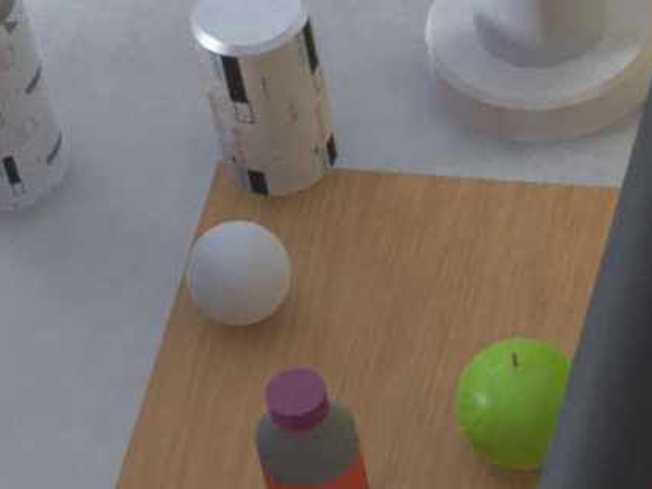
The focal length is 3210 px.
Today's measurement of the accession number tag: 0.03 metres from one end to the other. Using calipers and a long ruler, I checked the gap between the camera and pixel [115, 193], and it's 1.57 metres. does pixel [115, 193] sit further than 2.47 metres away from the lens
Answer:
no
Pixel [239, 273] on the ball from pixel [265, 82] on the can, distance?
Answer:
0.09 metres
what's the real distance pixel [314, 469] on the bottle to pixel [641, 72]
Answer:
0.3 metres
